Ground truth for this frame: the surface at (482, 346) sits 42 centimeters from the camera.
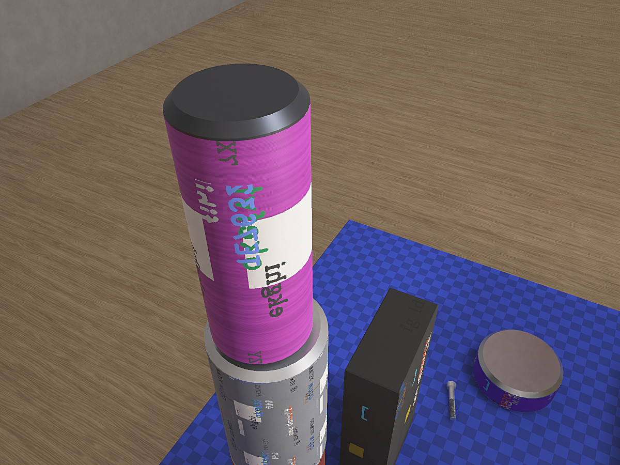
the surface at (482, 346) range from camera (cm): 42
